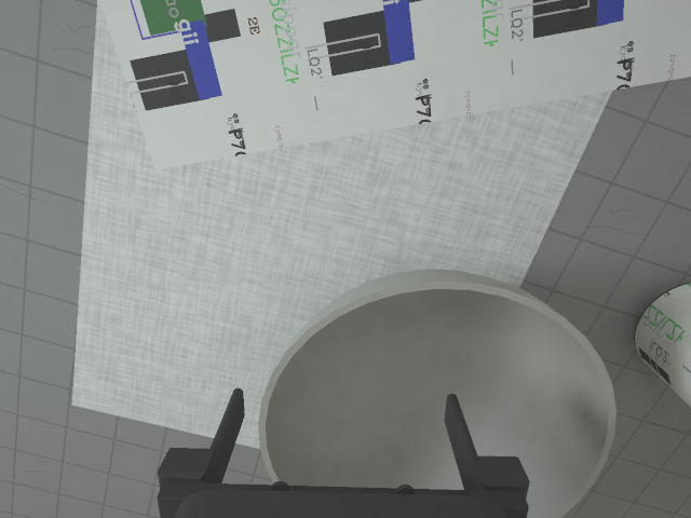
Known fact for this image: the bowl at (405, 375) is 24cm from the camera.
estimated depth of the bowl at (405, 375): 24cm.
